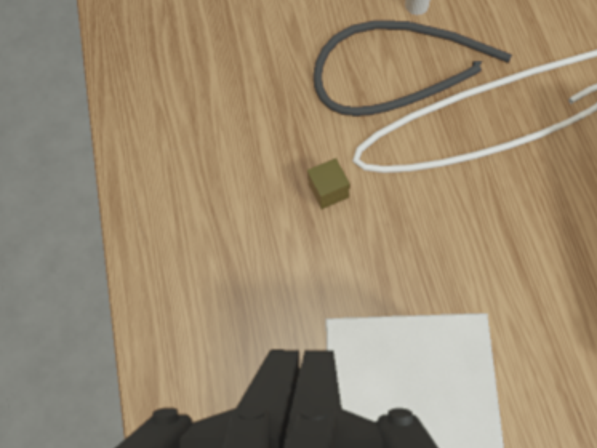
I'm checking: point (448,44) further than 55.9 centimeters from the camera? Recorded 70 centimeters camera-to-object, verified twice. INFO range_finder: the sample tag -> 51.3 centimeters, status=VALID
Yep.

